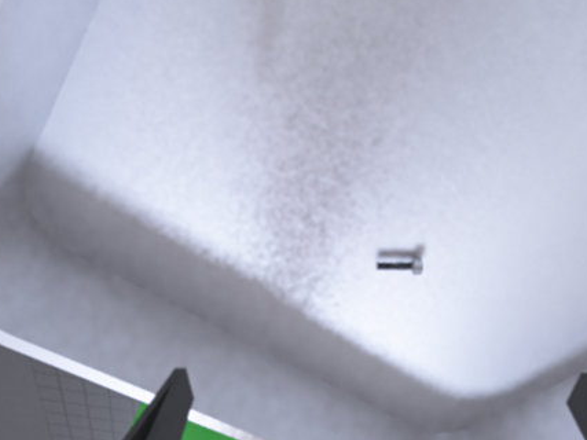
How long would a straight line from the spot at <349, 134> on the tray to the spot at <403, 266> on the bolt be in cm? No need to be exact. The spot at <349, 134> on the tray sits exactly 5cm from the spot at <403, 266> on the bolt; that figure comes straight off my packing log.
5cm
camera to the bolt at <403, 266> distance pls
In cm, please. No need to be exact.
about 13cm
